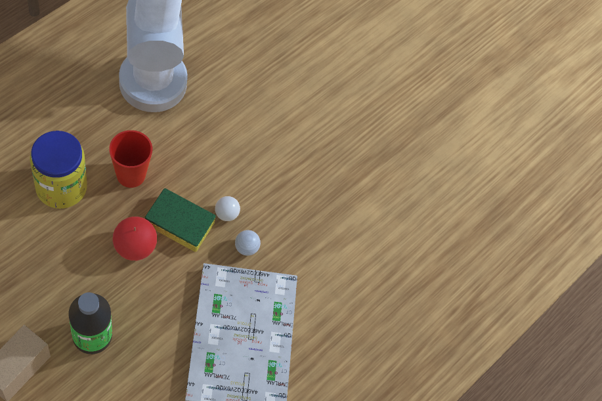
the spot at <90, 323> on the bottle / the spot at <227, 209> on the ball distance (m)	0.32
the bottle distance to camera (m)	1.5
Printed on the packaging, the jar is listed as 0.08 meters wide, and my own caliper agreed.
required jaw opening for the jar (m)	0.08
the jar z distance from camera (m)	1.55
